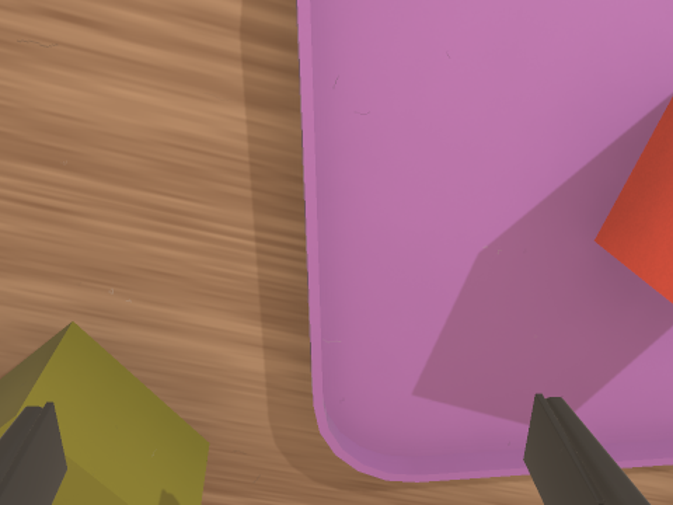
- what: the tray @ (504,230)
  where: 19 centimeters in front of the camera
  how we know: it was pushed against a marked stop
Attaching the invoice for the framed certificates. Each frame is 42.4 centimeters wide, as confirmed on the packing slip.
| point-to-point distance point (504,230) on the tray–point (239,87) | 8.8 centimeters |
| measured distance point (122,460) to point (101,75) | 10.5 centimeters |
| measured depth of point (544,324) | 20.4 centimeters |
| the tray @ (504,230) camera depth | 19 centimeters |
